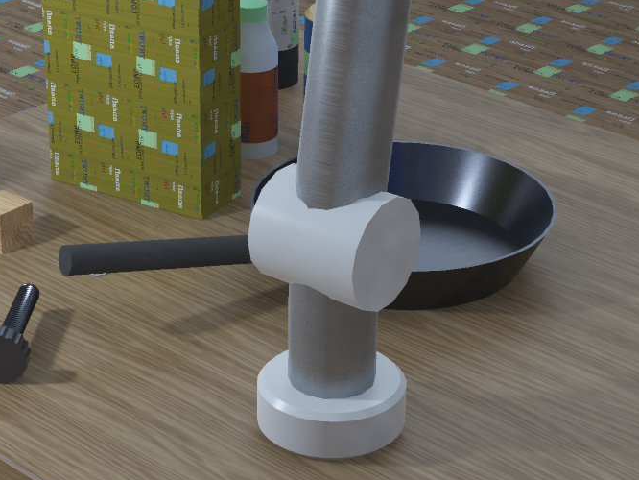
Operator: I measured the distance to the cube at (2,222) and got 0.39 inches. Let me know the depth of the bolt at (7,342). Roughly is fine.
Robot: 47 inches
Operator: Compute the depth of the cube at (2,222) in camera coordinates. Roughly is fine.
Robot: 0.39 inches can't be right. It looks like about 54 inches.
